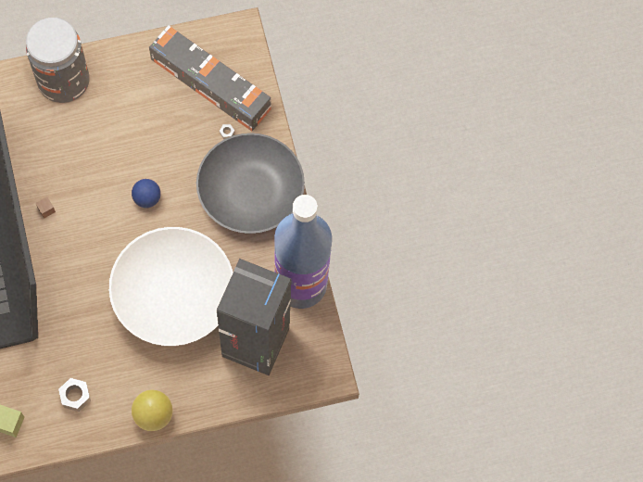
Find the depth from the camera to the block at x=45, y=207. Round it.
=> 2.1m
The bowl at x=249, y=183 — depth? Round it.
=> 2.1m
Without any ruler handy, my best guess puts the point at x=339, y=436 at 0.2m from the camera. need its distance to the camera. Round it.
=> 2.7m
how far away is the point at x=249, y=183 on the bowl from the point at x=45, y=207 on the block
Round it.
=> 0.3m
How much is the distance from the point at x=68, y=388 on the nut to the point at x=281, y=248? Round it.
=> 0.4m
